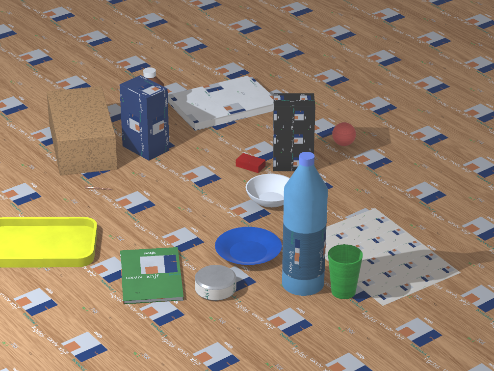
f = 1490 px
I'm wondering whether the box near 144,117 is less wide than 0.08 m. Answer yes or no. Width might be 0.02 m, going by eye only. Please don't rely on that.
no

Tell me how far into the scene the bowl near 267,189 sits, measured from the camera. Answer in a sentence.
The camera sees the bowl near 267,189 at a depth of 3.39 m.

